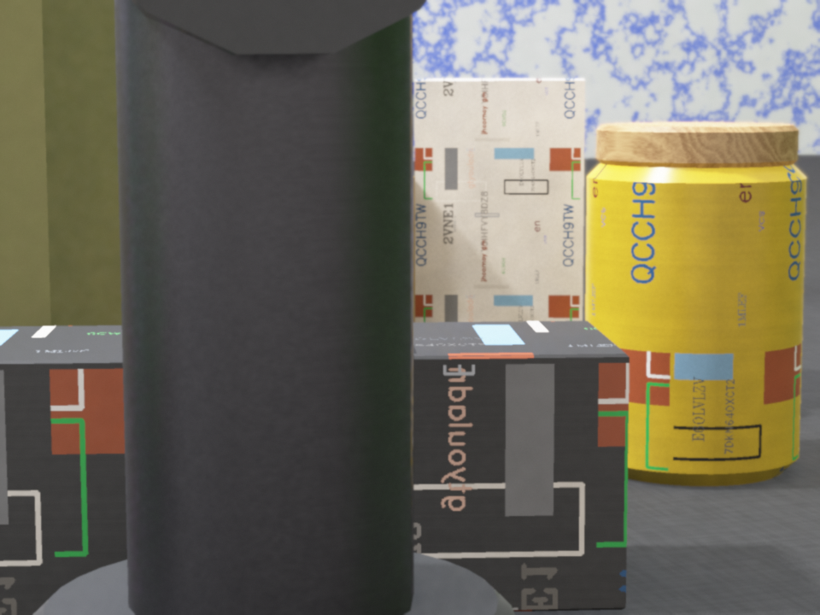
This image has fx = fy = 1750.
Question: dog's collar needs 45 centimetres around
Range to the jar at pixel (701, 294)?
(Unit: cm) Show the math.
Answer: Actual span ≈ 8.1 cm
Opposite edges: (586, 302), (802, 305)
Span in pixels = √((802 − 586)² + (305 − 302)²) = 216 px
Depth = focal length × actual span ÷ span in pixels = 1750 × 8.1 ÷ 216 = 65.6 cm
